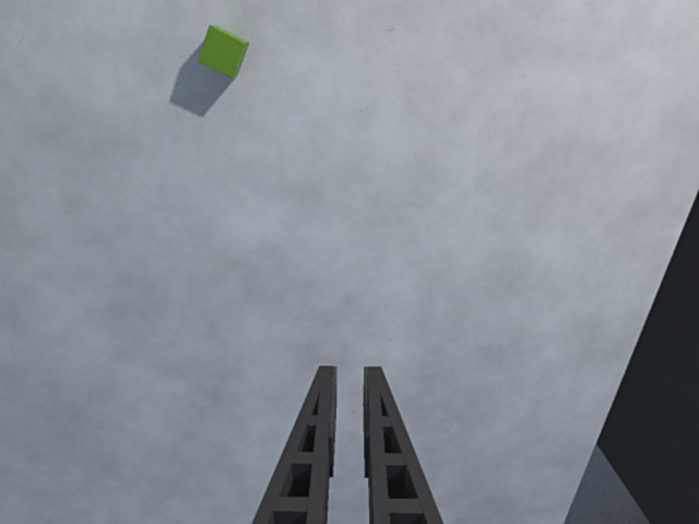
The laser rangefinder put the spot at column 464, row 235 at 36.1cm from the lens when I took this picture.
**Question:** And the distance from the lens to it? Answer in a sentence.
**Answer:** No need to estimate: it's 36.1cm.

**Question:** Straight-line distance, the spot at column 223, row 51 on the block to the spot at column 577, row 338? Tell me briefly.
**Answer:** 35.8cm

